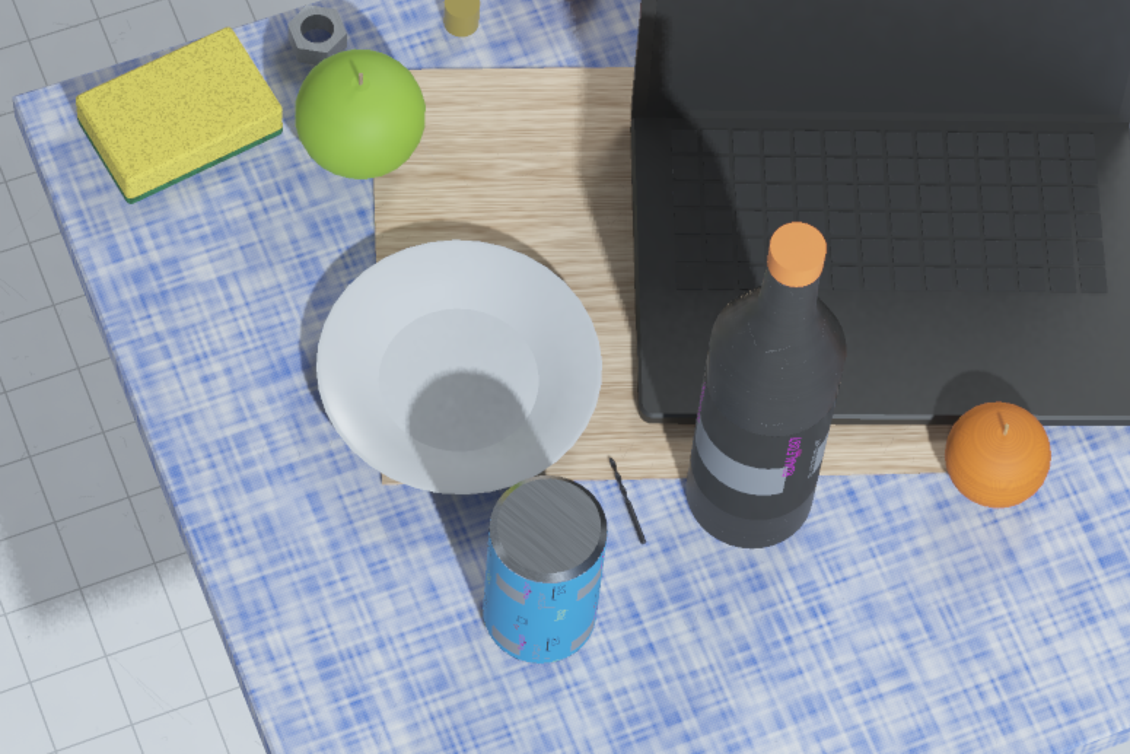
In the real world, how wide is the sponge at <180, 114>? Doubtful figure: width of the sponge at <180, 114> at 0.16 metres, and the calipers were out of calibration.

Around 0.07 metres

